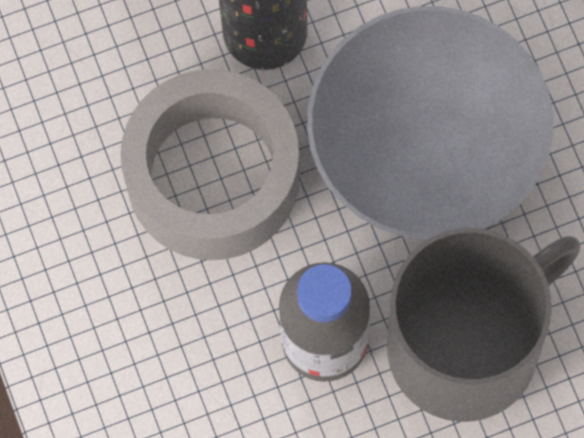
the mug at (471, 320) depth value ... 1.57 metres
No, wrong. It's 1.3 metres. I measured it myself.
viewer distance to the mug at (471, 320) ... 1.3 metres
